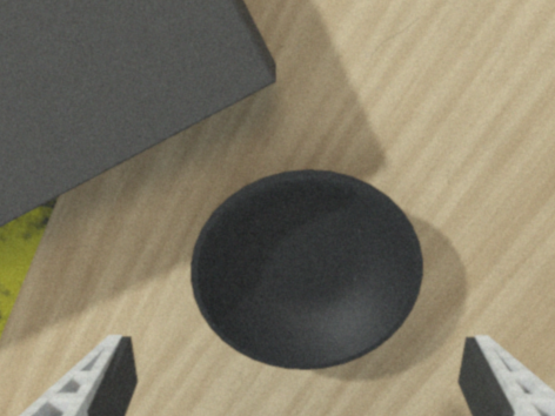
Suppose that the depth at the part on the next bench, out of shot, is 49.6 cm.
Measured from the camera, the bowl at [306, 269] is 23.9 cm away.
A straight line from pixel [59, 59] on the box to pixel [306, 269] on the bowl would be 13.8 cm long.
